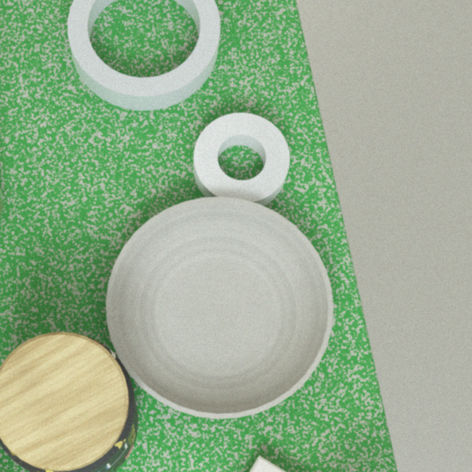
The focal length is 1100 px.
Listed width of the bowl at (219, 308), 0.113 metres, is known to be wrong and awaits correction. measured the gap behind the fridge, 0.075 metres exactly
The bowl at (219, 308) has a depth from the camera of 0.709 metres.
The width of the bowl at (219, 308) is 0.141 metres.
